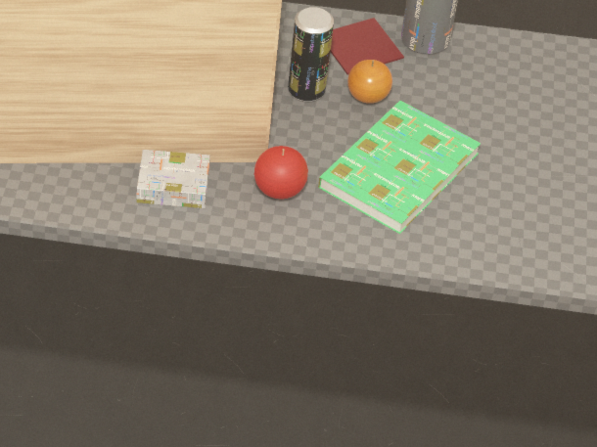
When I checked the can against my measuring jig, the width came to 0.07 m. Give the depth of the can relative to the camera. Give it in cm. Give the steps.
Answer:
Actual span = 7.0 cm (given)
Edge pixels: (291, 52), (328, 56)
Apparent span = √((328 − 291)² + (56 − 52)²) = 37 px
Focal length ≈ 1780 px
Distance = focal length × actual span / apparent span = 1780 × 7.0 / 37 = 336.8 cm
